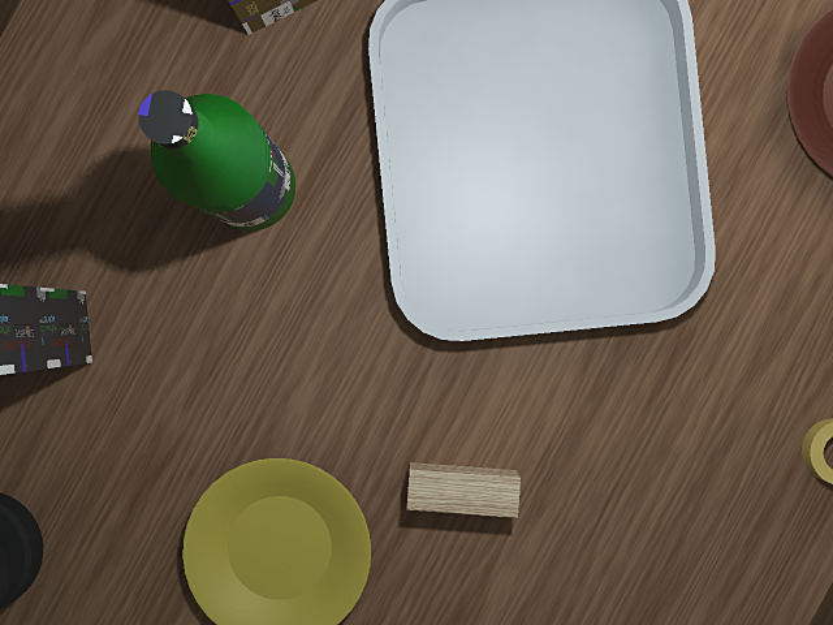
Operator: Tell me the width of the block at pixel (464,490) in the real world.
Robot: I'd put it at 3.8cm.
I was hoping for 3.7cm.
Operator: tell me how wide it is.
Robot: Close to 3.8cm.
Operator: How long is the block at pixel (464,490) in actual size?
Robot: 8.8cm or so.
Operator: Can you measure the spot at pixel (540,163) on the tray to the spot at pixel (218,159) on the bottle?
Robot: About 32.3cm apart.
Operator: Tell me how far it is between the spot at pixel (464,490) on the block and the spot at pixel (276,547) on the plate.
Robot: It comes to 17cm.
